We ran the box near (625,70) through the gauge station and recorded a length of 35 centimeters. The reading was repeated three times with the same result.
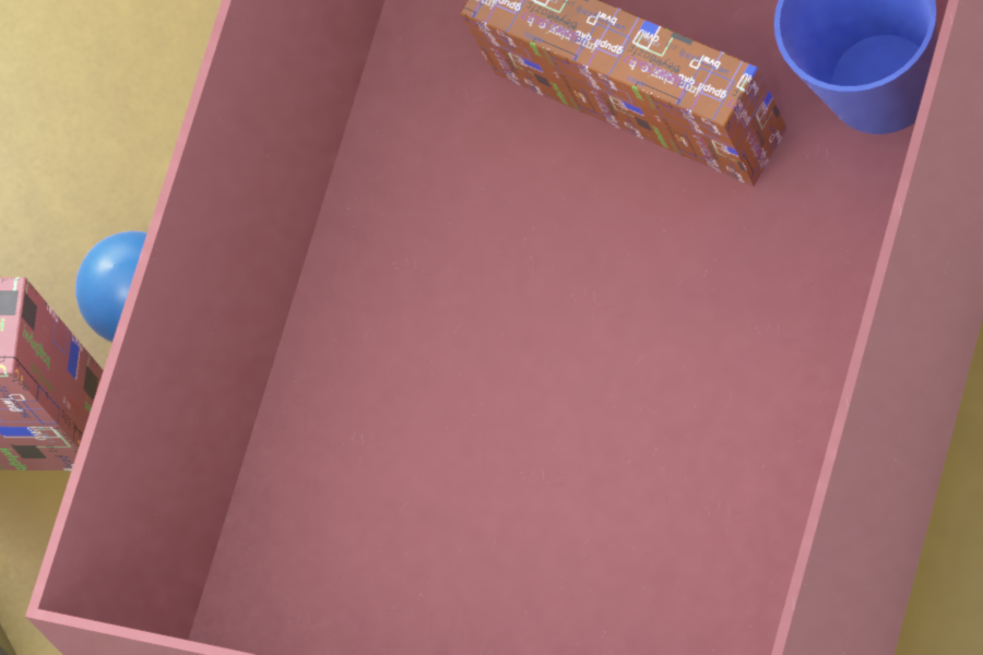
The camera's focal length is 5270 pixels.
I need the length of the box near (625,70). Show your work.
Physical size = 35.0 cm (as stated)
So the length is 35.0 cm.
